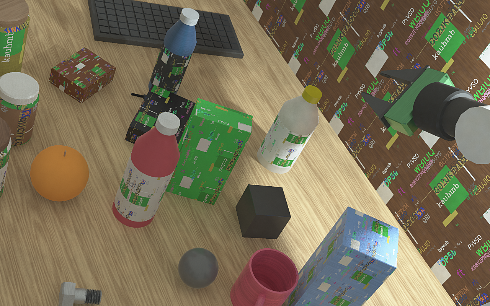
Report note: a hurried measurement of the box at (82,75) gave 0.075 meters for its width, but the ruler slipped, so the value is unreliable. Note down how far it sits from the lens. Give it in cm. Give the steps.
True size ~ 7.8 cm
Edge pixels: (62, 61), (102, 88)
Apparent size = sqrt((102 - 62)**2 + (88 - 61)**2) = 48 px
Focal length ~ 670 px
Depth = focal length * true size / apparent size = 670 * 7.8 / 48 = 108.9 cm
